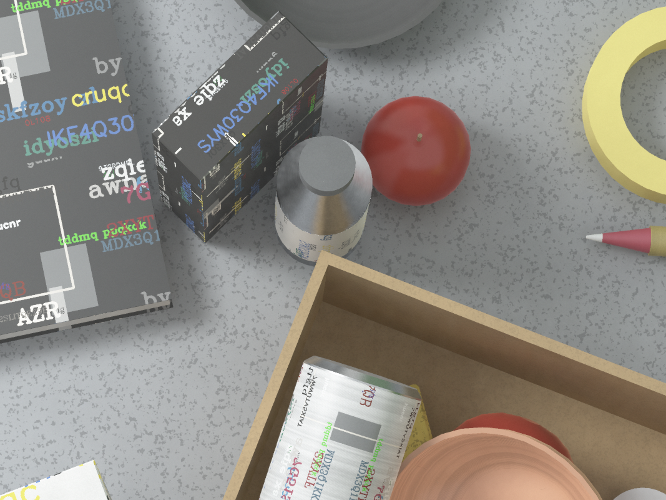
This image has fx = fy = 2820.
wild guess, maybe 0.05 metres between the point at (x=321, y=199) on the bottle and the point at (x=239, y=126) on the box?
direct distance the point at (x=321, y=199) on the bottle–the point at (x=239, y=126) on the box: 0.06 metres
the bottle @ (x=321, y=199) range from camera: 1.51 metres
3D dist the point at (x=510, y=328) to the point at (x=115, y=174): 0.26 metres
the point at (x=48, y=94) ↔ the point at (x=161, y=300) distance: 0.14 metres
